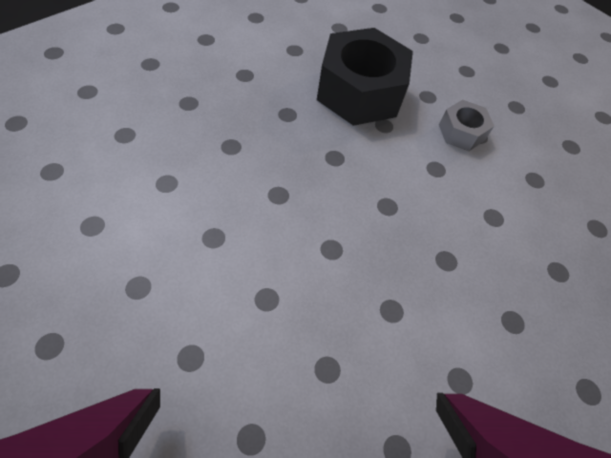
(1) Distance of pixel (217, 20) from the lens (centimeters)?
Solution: approximately 19.1 centimeters
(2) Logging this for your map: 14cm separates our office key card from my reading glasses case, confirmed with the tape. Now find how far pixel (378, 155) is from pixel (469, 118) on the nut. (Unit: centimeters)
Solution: approximately 4.1 centimeters
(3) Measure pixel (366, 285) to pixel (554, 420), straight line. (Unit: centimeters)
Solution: approximately 6.2 centimeters
